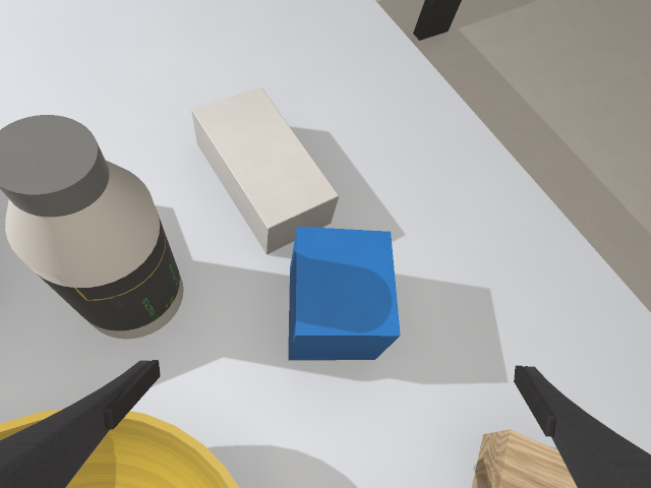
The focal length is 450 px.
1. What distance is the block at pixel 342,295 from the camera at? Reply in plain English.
Approximately 21.4 cm.
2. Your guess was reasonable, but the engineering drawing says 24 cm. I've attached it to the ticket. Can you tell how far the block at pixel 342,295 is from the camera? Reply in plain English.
24 cm.
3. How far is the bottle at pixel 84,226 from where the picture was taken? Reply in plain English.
The camera is 17.6 cm from the bottle at pixel 84,226.
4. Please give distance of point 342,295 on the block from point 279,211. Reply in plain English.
7.2 cm
